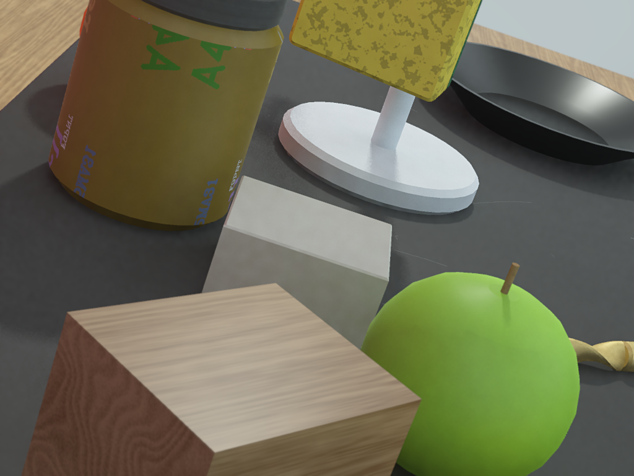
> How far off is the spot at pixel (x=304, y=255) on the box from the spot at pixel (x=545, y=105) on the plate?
45.2 cm
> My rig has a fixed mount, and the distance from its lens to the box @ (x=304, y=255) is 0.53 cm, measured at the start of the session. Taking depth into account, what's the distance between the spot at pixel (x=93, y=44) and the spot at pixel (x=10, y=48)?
280 cm
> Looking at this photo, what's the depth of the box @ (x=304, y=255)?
It looks closer to 48.4 cm, so I'd double-check that 0.53 cm.
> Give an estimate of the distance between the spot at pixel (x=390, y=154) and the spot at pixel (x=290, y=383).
33.5 cm
